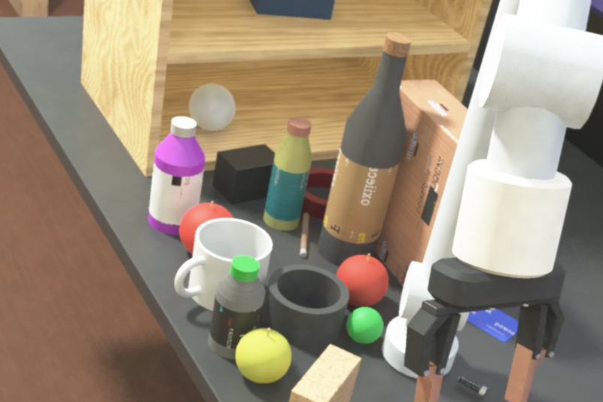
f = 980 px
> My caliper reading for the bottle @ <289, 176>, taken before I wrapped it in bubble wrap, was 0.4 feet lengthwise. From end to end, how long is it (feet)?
0.4
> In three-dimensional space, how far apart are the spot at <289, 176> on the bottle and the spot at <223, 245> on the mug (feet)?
0.4
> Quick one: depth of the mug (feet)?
3.1
